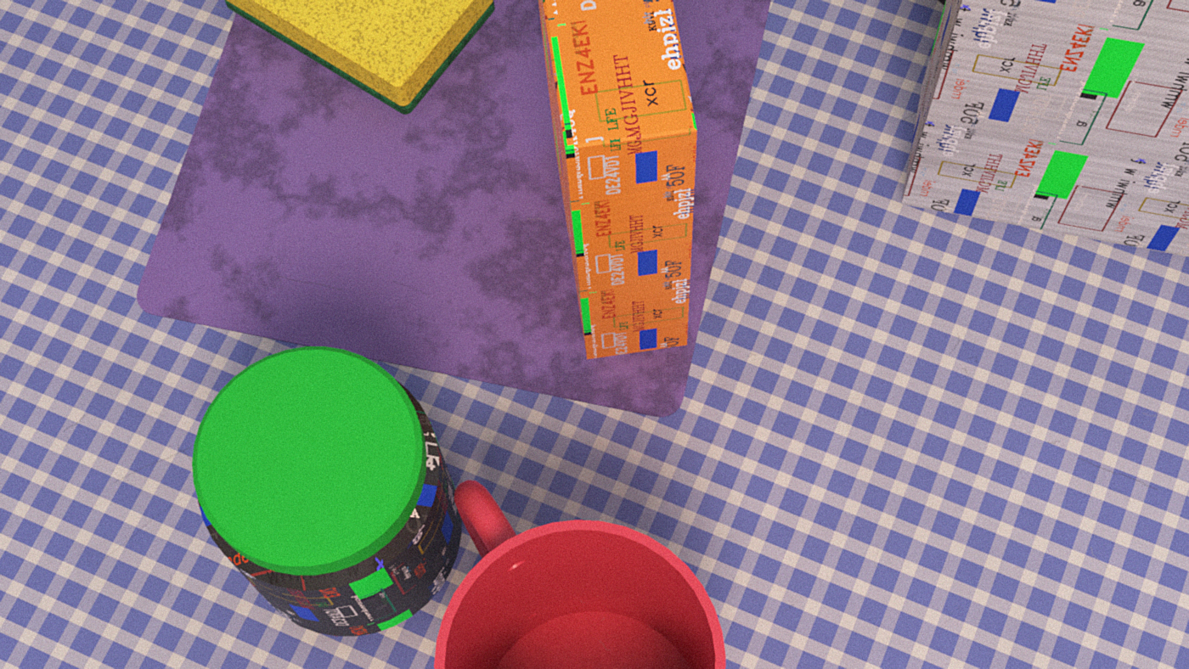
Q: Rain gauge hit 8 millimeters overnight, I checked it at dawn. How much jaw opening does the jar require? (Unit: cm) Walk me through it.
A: Distance ≈ 53.9 cm
Edges: (241, 573), (420, 407)
Apparent size = √((420 − 241)² + (573 − 407)²) = 244 px
Focal length ≈ 1690 px
Physical size = distance × apparent size / focal length = 53.9 × 244 / 1690 = 7.8 cm
